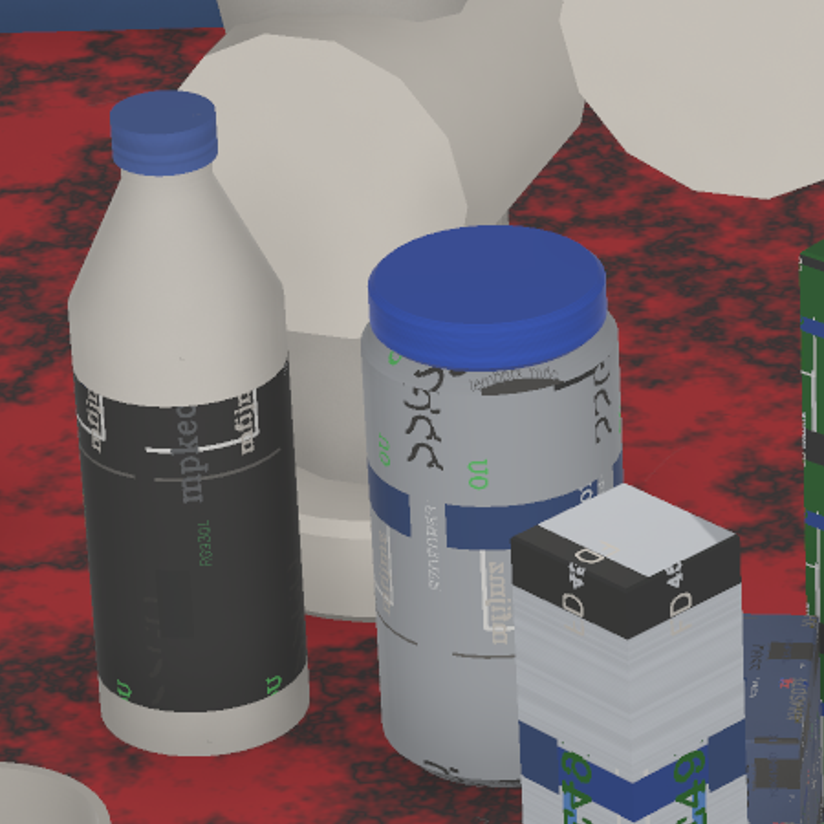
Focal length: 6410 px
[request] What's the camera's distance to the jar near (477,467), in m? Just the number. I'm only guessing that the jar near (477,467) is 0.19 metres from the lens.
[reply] 1.81
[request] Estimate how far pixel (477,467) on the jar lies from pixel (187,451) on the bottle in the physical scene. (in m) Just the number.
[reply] 0.09
